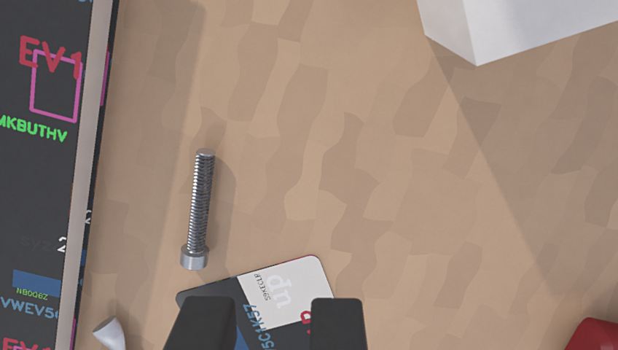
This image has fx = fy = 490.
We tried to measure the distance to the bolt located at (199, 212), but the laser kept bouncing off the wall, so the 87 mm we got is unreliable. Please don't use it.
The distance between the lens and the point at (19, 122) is 132 mm.
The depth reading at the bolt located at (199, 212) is 155 mm.
